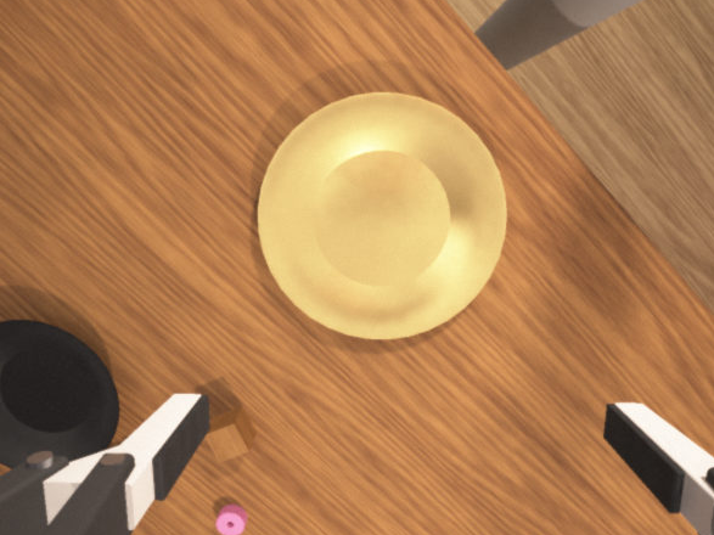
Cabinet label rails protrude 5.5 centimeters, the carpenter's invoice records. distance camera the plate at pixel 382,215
Around 43.5 centimeters
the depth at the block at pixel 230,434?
Around 45.9 centimeters
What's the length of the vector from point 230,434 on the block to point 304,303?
Around 14.1 centimeters
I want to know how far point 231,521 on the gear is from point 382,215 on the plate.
Around 34.1 centimeters
